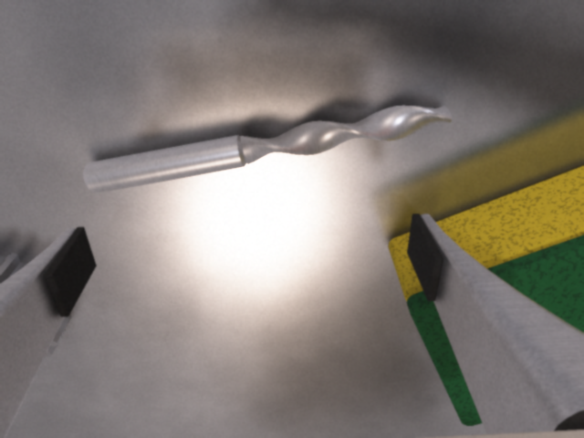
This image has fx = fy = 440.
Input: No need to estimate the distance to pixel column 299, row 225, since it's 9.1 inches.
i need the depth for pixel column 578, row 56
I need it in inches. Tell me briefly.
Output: It's 7.3 inches away.
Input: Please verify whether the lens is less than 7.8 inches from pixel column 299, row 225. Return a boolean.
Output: false
